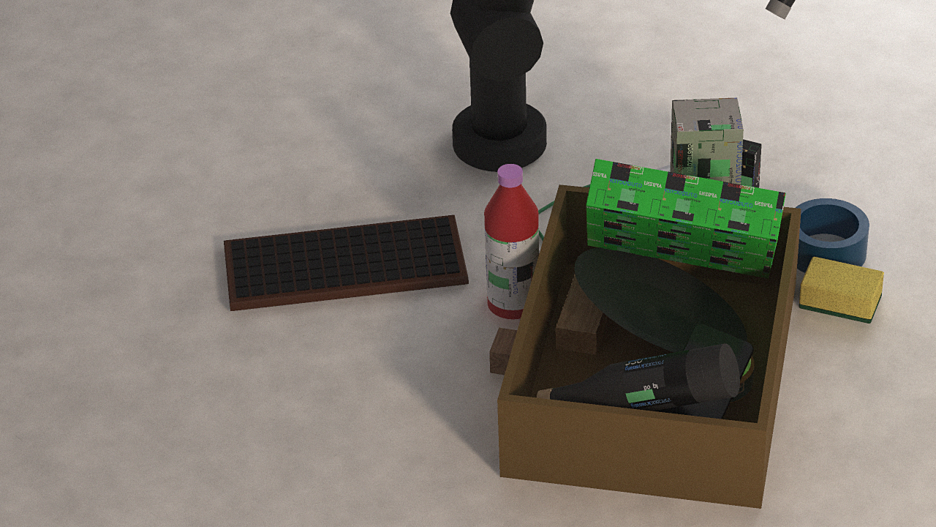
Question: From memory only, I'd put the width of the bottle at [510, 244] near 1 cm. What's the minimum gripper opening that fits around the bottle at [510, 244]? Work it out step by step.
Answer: Distance: about 286.5 cm
Opposite edges: (485, 242), (538, 240)
Size in pixels = sqrt((538 - 485)^2 + (242 - 240)^2) = 53 px
Focal length: about 2360 px
True size = distance * size in pixels / focal length = 286.5 * 53 / 2360 = 6.4 cm
